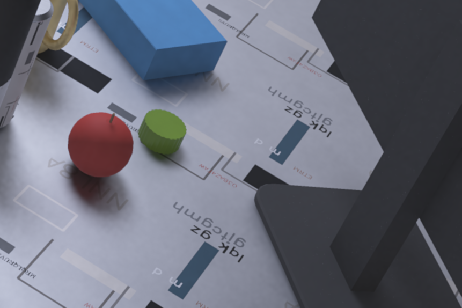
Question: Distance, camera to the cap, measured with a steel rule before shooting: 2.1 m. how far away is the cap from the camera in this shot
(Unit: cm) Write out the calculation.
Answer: Distance ~ 210.0 cm (from the question)
There's nothing to calculate: the depth is 210.0 cm.
